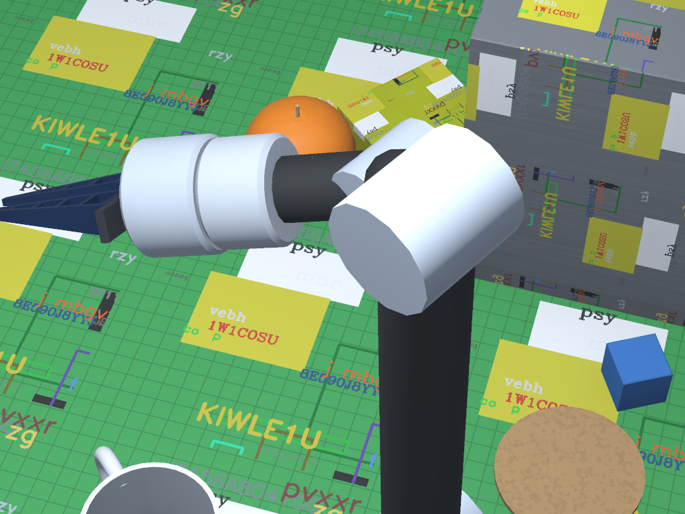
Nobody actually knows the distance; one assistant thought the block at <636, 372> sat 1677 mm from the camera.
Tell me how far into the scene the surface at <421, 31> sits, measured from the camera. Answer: That's 1233 mm.
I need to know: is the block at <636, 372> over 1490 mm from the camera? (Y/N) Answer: N.
